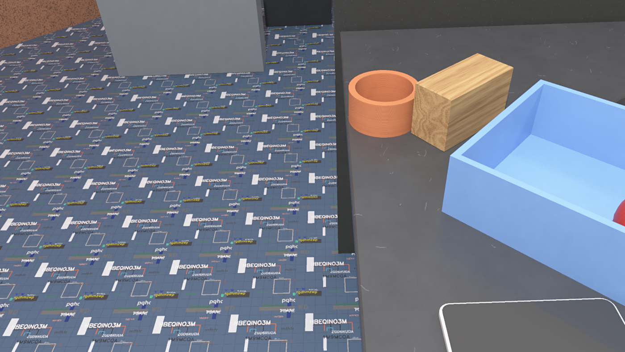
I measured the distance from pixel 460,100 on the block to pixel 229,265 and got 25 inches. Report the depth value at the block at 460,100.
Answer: 17.6 inches
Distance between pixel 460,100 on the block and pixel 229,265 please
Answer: 25 inches
